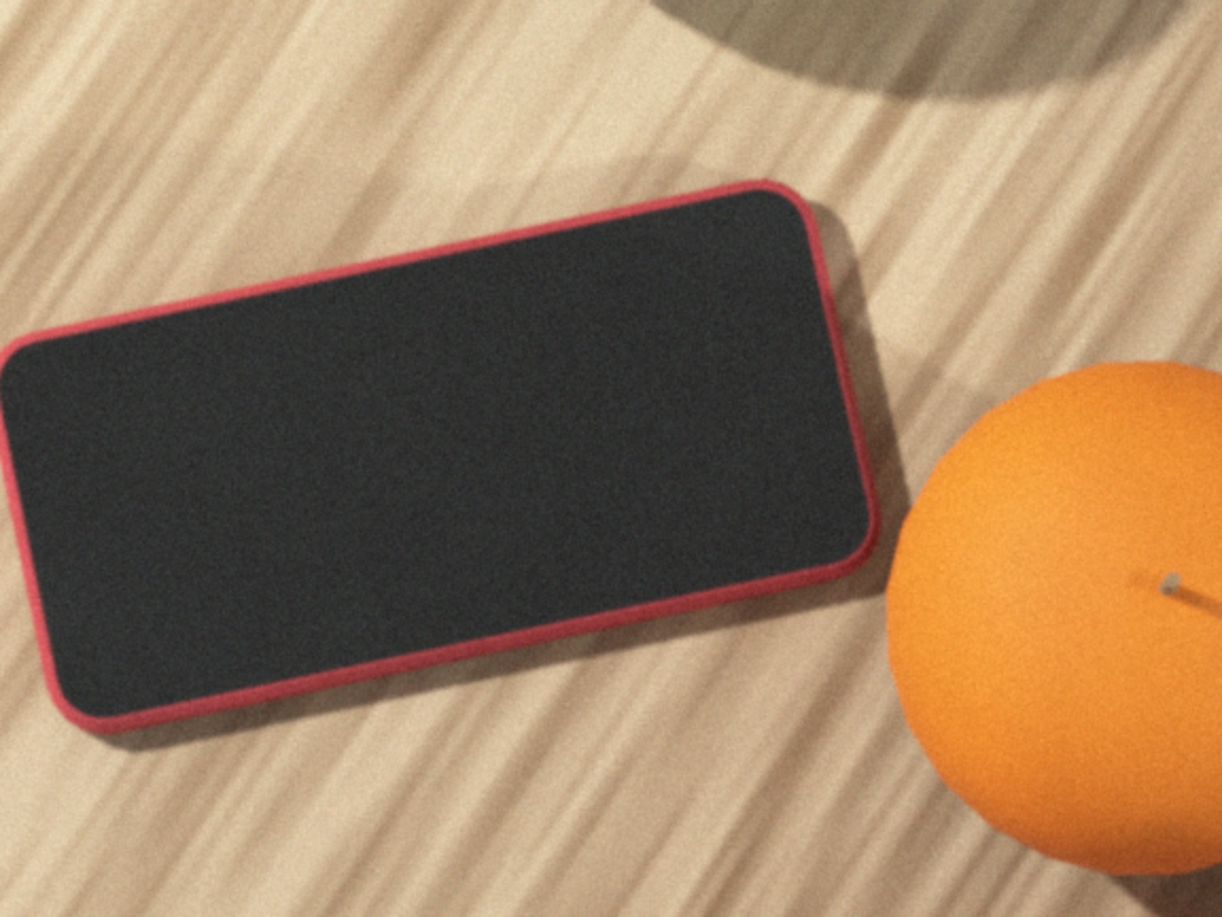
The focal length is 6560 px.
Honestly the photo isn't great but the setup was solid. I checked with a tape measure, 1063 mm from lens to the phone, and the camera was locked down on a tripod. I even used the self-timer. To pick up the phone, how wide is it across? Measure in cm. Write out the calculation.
Distance from the camera: about 106.3 cm (your figure)
Endpoints: (390, 255), (475, 656)
Apparent span = sqrt((475 - 390)^2 + (656 - 255)^2) = 410 px
Real span = distance from the camera * apparent span / focal length = 106.3 * 410 / 6560 = 6.6 cm
